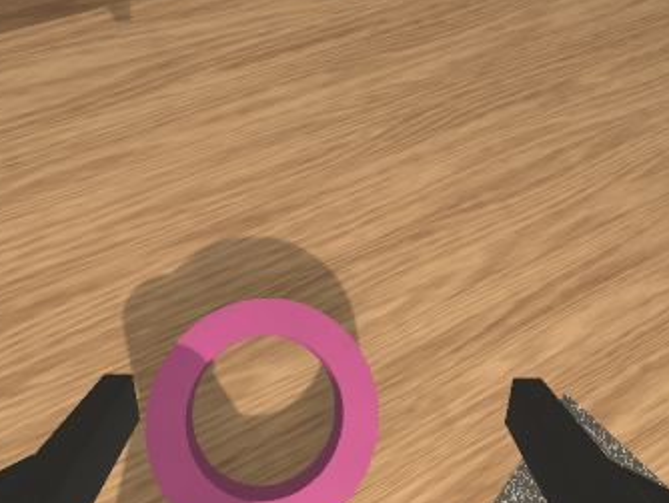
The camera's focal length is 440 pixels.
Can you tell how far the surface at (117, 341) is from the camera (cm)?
22.9 cm

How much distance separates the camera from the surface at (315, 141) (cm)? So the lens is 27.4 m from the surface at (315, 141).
About 27.4 cm, going by the photo. Is 27.4 m a typo?

